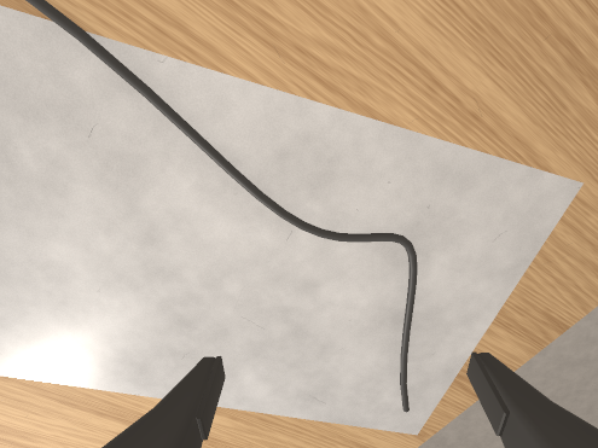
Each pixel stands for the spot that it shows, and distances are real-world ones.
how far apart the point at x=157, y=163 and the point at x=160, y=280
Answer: 8.9 centimetres
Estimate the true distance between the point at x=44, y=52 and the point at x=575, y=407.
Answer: 245.7 centimetres
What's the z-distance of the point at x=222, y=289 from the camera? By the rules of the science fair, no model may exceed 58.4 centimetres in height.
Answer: 26.6 centimetres
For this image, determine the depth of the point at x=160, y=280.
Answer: 26.2 centimetres
